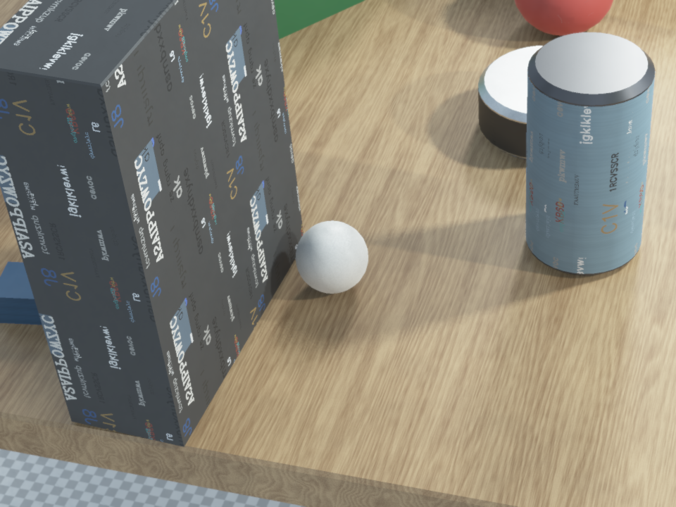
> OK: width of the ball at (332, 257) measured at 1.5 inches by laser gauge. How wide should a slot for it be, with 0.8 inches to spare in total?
2.3 inches
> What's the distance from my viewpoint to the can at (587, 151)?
27.7 inches
